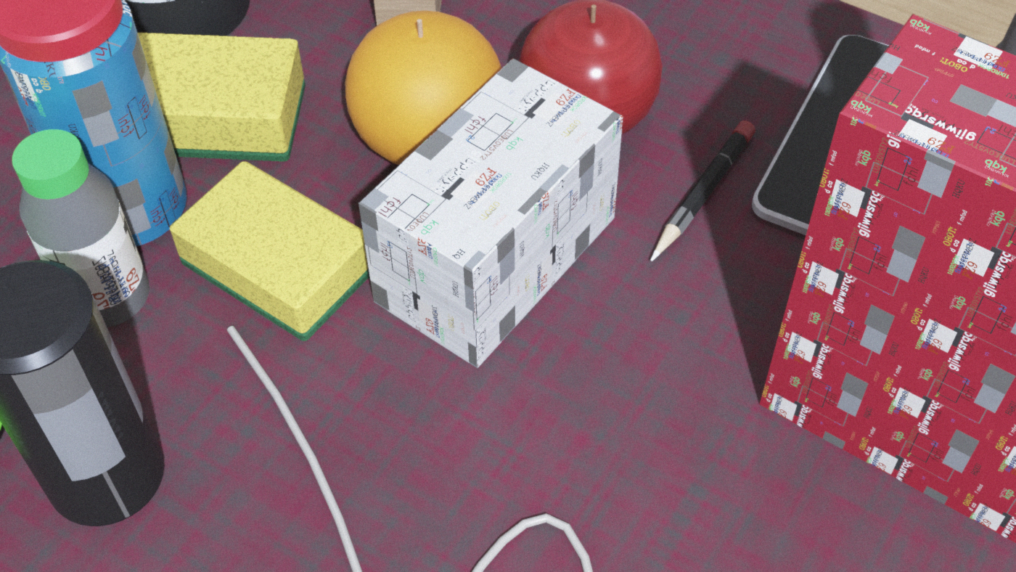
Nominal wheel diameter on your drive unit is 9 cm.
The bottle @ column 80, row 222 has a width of 4 cm.
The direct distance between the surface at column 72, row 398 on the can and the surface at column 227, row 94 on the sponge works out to 24 cm.
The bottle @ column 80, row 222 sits 60 cm from the camera.
